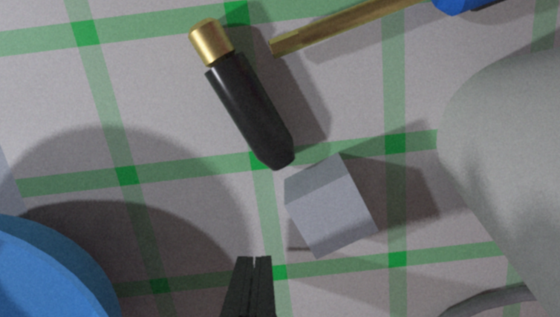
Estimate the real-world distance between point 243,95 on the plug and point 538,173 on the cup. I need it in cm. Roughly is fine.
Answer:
roughly 8 cm
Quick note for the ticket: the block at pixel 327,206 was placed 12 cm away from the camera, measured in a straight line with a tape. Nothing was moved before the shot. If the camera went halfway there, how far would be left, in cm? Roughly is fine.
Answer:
That comes to 6 cm.
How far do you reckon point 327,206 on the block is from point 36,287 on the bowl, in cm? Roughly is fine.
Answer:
15 cm
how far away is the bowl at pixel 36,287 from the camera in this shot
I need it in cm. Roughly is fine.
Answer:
16 cm.
